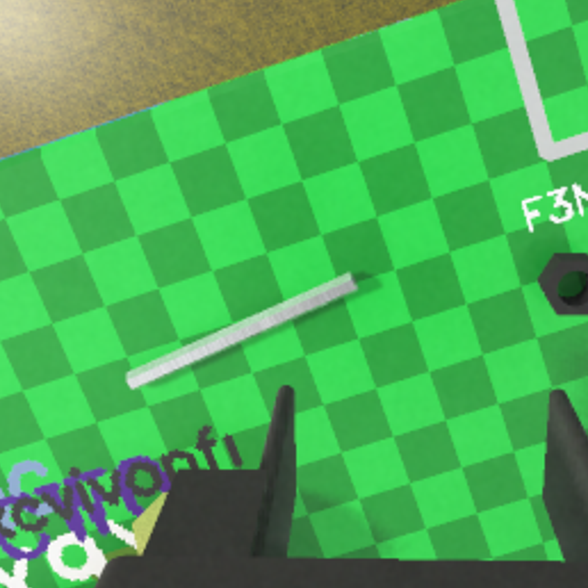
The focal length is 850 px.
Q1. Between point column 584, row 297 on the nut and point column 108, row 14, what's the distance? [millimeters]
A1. About 811 mm.

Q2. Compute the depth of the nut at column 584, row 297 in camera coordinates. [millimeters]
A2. Approximately 188 mm.

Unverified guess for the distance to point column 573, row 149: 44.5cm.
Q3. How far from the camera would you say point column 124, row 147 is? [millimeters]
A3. 188 mm, roughly.

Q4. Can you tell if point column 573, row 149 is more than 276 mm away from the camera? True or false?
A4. false

